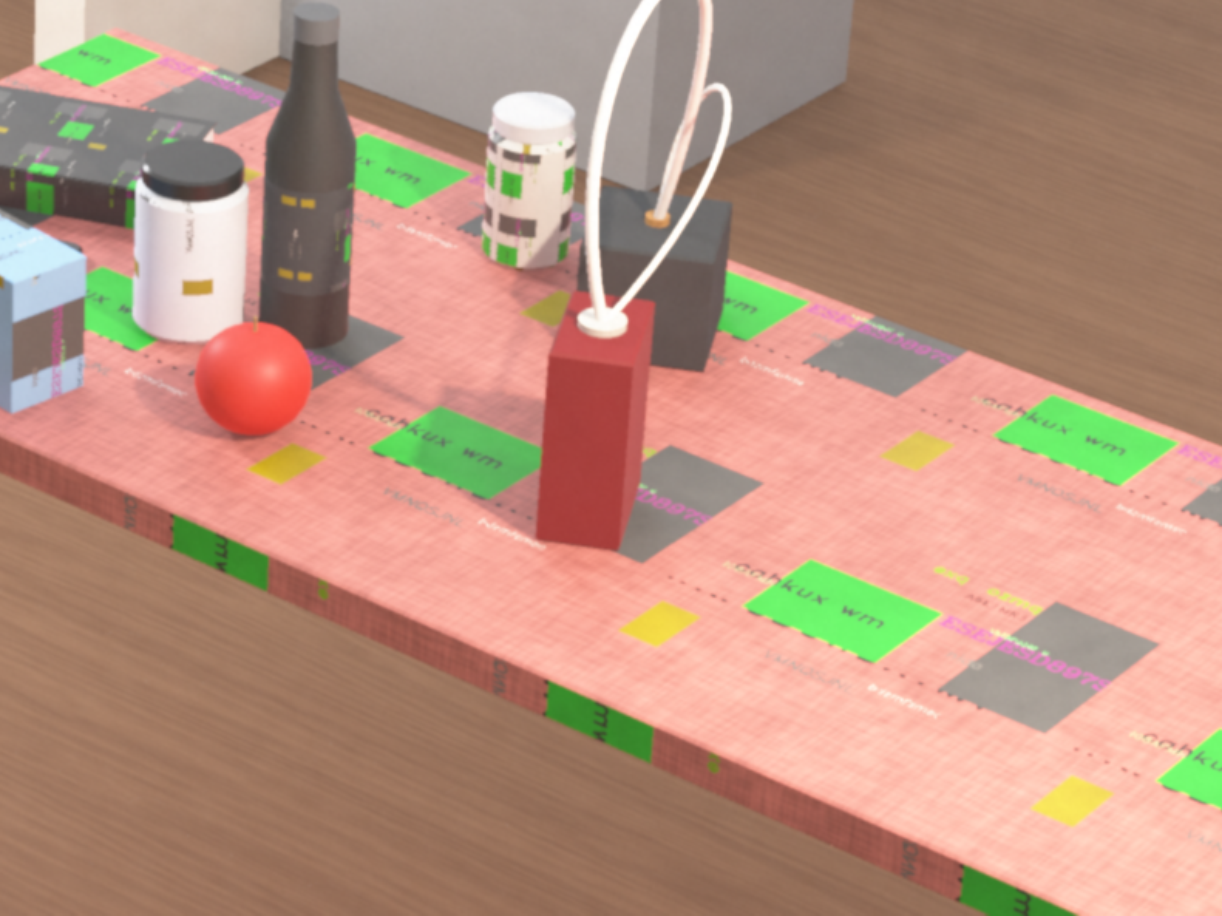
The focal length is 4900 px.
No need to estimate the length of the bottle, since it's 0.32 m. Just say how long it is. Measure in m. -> It's 0.32 m long.
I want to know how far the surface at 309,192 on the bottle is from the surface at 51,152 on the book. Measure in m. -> It comes to 0.4 m.
